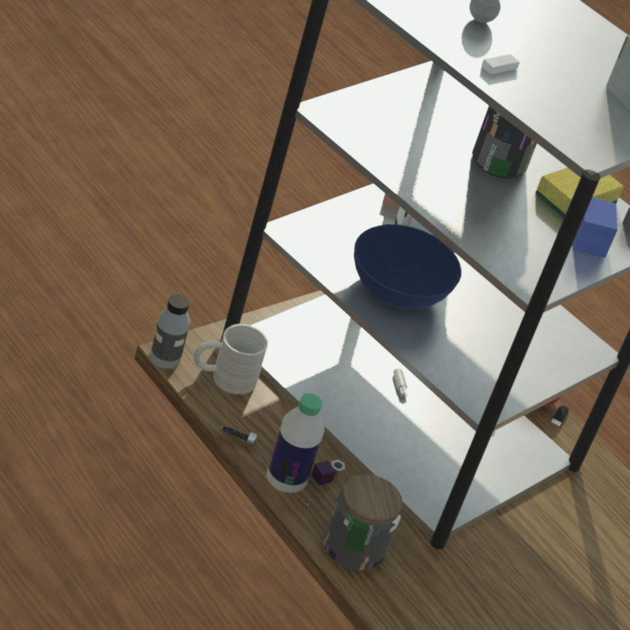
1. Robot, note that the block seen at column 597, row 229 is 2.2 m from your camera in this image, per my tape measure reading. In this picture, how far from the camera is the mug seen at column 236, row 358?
2.5 m
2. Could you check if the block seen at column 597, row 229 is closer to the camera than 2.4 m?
Yes
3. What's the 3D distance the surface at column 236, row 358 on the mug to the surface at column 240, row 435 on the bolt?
0.1 m
